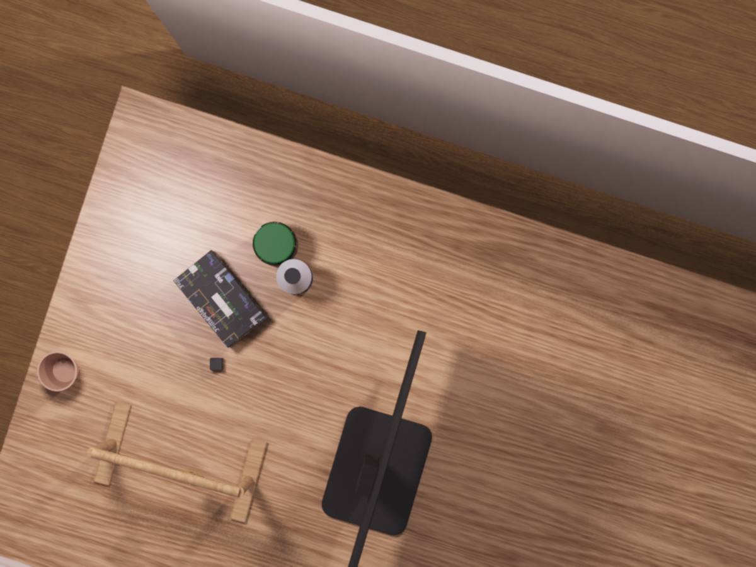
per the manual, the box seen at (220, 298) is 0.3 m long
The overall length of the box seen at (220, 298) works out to 0.3 m.
